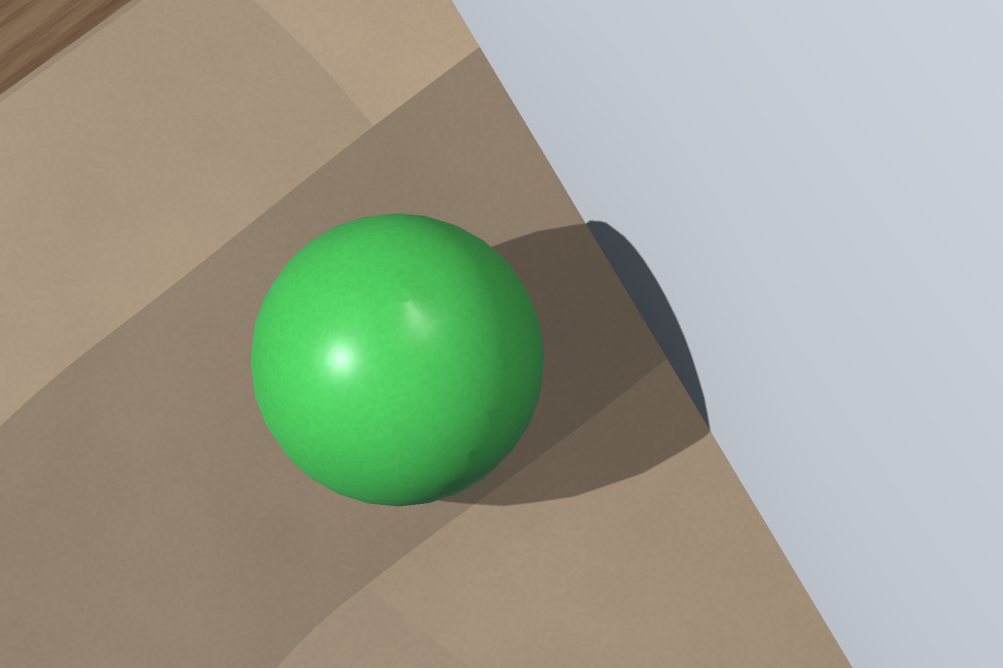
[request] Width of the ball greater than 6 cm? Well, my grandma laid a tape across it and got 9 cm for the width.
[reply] Yes.
